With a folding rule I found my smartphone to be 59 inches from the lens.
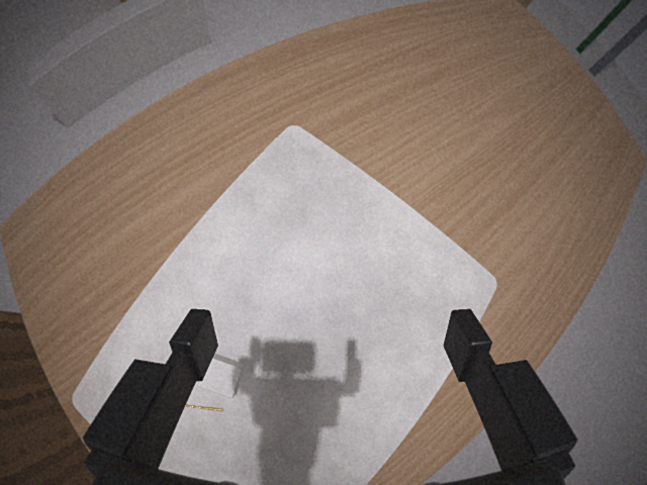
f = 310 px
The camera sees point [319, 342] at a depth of 13 inches.
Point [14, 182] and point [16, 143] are 10 inches apart.
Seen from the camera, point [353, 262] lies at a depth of 14 inches.
